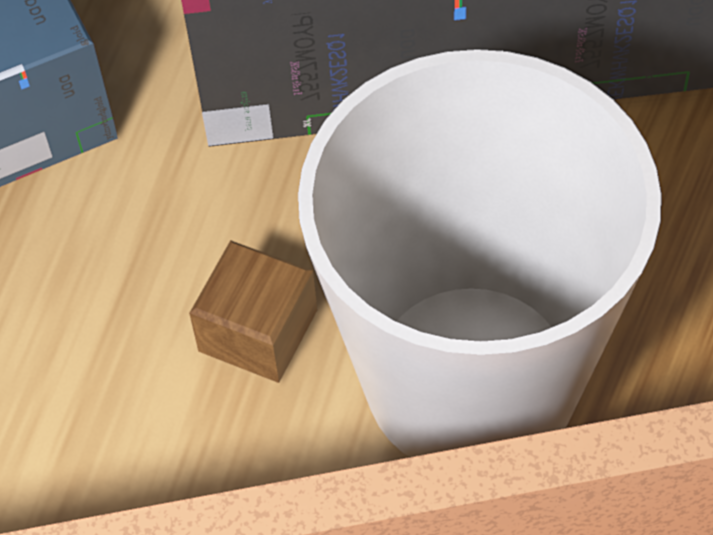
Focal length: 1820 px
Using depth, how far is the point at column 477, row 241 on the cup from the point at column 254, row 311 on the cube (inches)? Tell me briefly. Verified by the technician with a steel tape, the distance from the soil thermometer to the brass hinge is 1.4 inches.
Somewhere around 2.3 inches.

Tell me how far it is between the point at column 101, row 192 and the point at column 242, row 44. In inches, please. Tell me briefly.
approx 2.5 inches

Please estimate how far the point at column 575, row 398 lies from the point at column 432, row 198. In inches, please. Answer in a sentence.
It comes to 2.4 inches.

